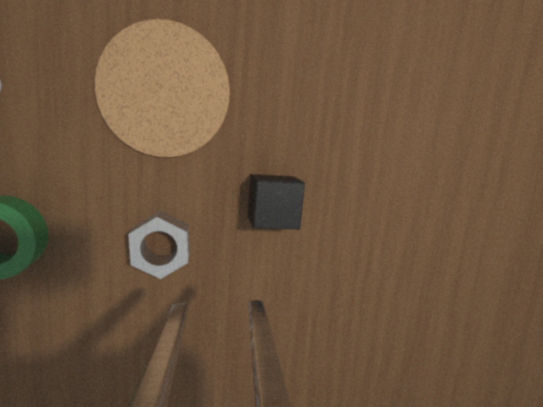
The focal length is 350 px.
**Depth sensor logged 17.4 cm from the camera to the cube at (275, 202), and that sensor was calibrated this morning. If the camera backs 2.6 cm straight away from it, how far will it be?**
20 cm

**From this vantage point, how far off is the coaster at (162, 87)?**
17.3 cm

